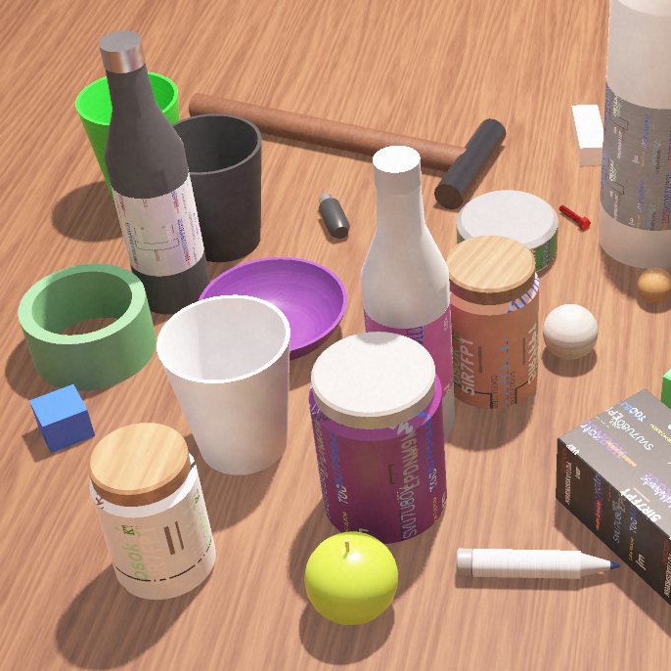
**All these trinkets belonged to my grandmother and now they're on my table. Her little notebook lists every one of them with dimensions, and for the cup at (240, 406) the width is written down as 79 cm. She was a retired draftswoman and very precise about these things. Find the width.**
79 cm can't be right. It looks like about 79 millimeters.

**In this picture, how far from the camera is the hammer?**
1261 millimeters

